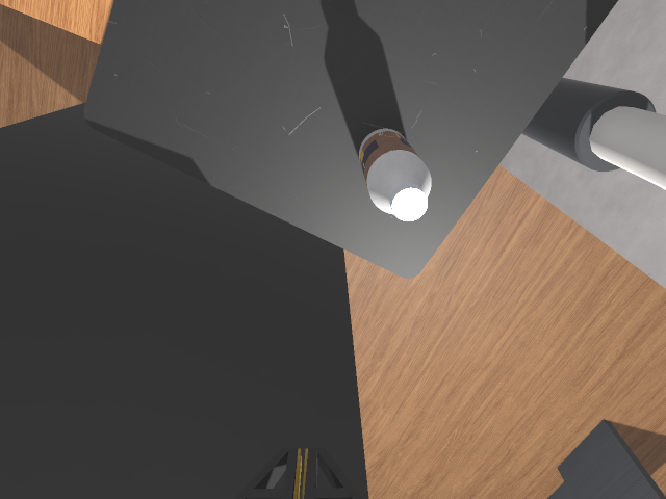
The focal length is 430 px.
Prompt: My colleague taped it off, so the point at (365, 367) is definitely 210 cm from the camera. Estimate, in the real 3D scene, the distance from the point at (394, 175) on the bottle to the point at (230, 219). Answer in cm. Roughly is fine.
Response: 80 cm

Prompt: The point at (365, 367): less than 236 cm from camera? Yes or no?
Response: yes

